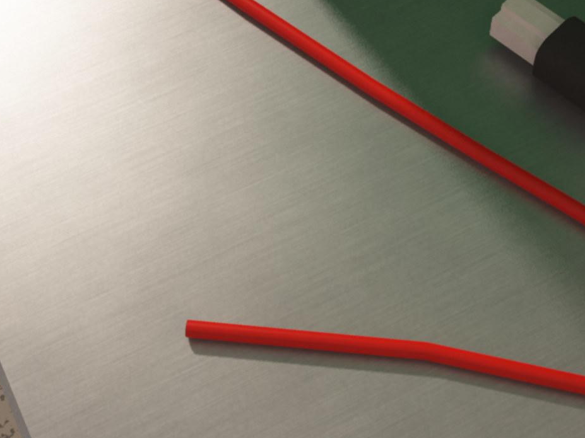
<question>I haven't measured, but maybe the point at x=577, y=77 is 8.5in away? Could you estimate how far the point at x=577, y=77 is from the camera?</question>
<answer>10.7in</answer>
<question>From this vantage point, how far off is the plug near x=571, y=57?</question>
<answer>10.7in</answer>
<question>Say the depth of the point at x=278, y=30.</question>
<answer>11.6in</answer>
